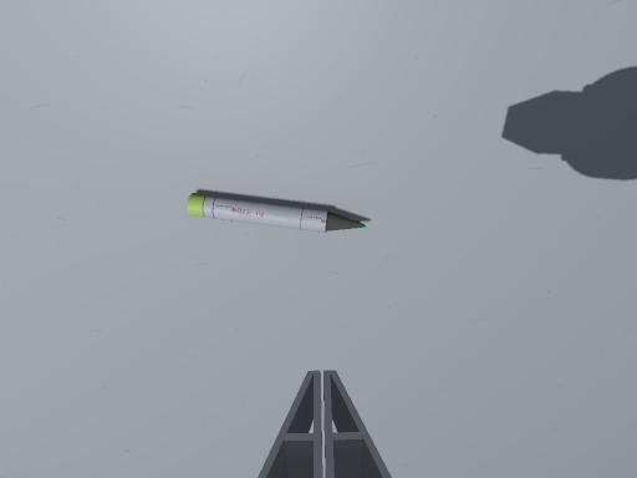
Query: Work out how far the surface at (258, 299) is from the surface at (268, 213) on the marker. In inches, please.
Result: 3.8 inches
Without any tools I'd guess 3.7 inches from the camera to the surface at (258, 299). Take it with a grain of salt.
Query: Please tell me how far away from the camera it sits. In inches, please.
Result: 14.5 inches
